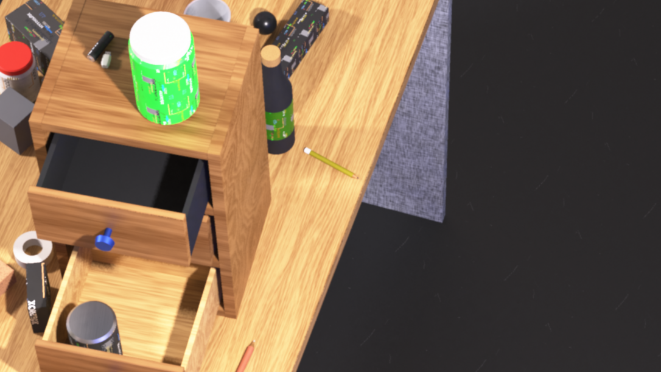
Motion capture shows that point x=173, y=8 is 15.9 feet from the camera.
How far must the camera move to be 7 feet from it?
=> 8.9 feet
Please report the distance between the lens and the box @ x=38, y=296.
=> 14.4 feet
